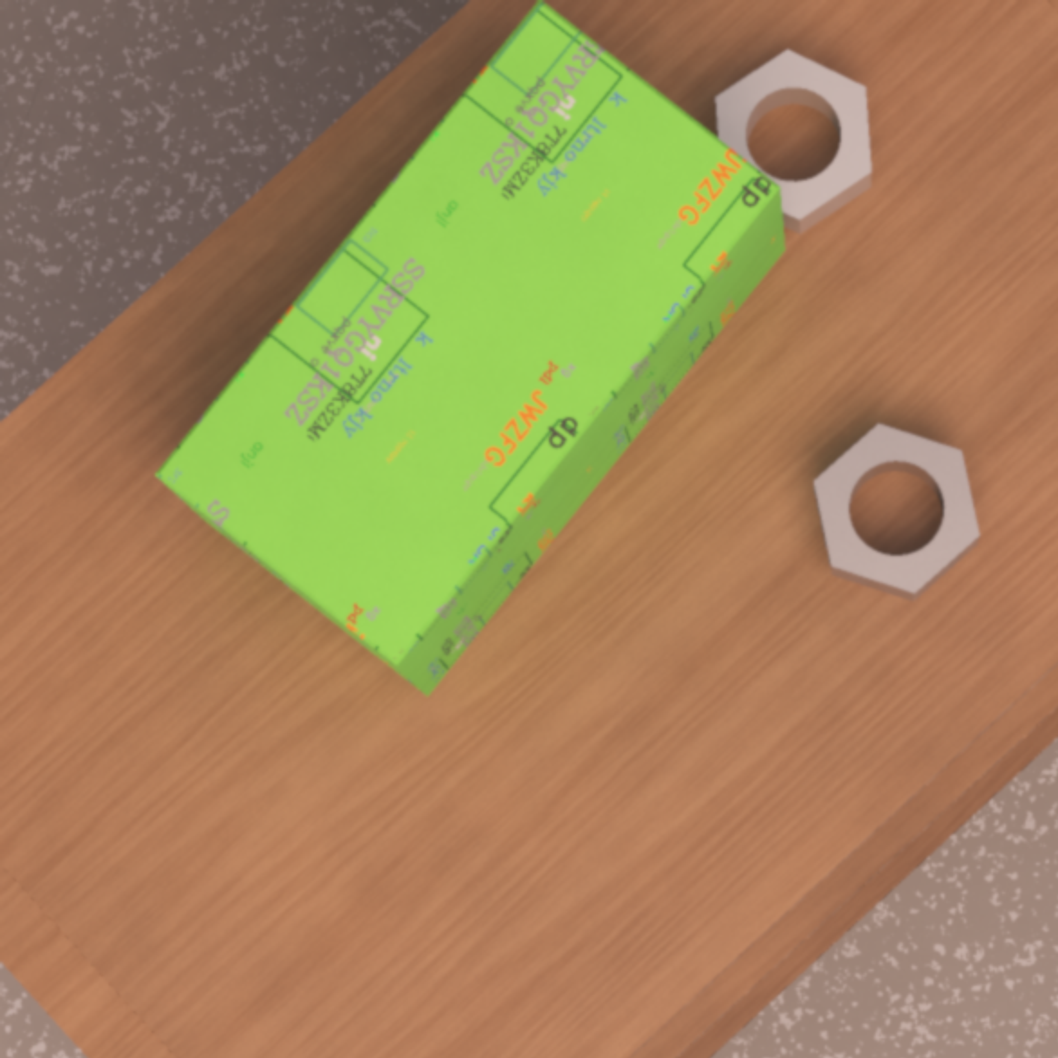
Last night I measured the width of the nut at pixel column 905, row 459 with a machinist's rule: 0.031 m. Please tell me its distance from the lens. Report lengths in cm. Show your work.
True size = 3.1 cm, as given
Edge pixels: (822, 528), (970, 497)
Size in the image = √((970 − 822)² + (528 − 497)²) = 151 px
Focal length ≈ 4730 px
Depth = focal length × true size ÷ size in the image = 4730 × 3.1 ÷ 151 = 97.1 cm
